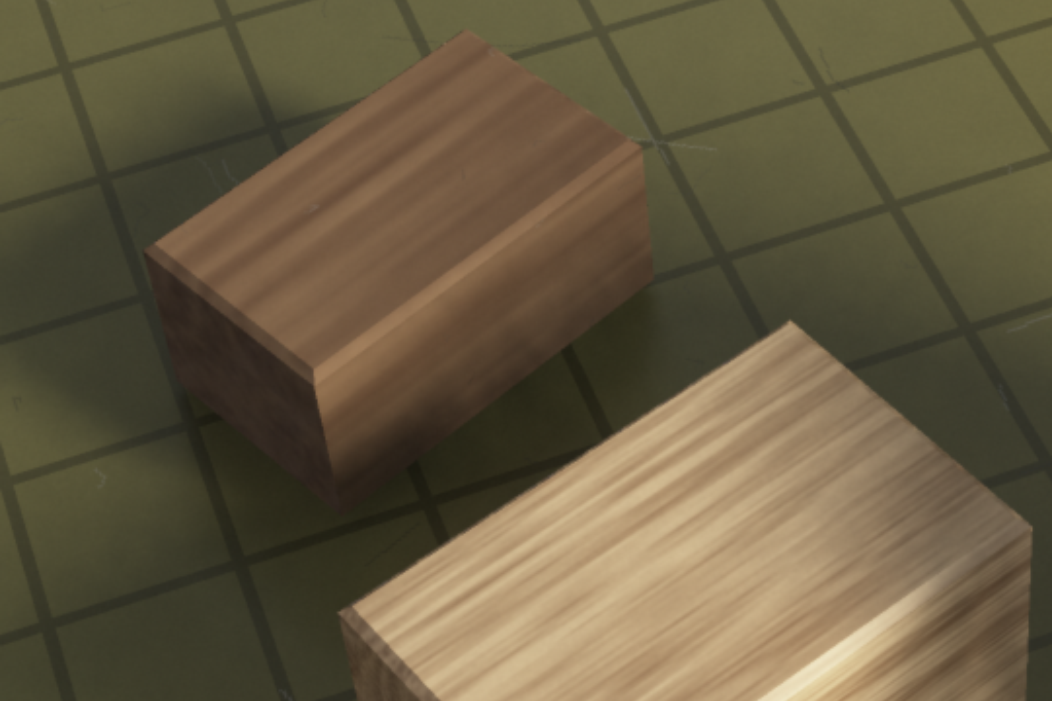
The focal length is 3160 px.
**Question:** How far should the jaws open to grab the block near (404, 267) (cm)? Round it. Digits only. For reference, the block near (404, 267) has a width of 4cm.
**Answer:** 4

